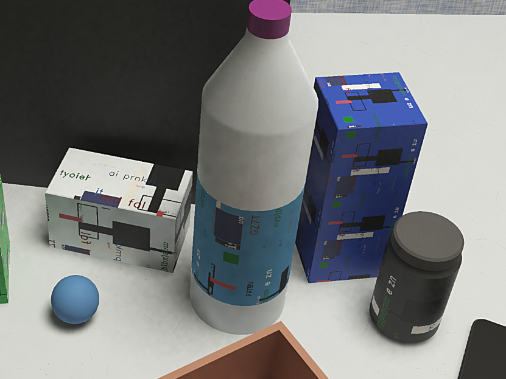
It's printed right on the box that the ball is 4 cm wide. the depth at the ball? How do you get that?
Physical size = 4.0 cm (given)
Endpoints: (51, 299), (98, 299)
Apparent size = 98 - 51 = 47 px
Focal length ≈ 890 px
Distance = focal length * physical size / apparent size = 890 * 4.0 / 47 = 75.7 cm
